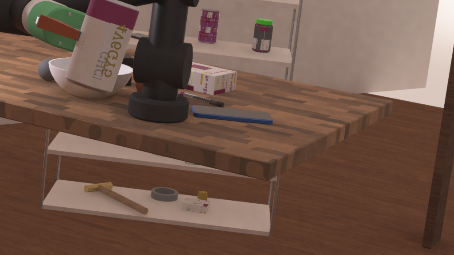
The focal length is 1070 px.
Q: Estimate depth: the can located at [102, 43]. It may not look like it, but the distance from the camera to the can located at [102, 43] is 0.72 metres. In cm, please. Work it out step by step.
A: Depth ≈ 72.0 cm (given)
No estimate is needed, so the answer is 72.0 cm.
